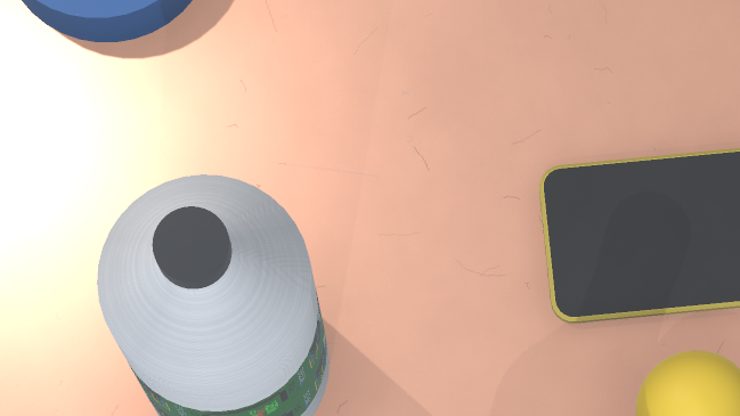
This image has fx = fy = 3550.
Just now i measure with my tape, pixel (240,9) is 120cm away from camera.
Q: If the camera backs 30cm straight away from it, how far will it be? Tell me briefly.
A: It works out to 150cm.
